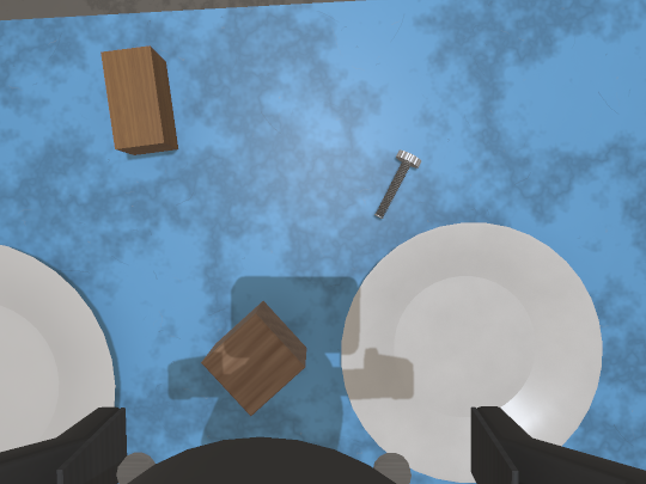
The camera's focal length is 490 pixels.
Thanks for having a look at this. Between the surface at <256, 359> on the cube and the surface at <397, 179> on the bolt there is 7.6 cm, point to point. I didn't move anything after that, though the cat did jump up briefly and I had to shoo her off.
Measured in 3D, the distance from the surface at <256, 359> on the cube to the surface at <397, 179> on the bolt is 7.6 cm.
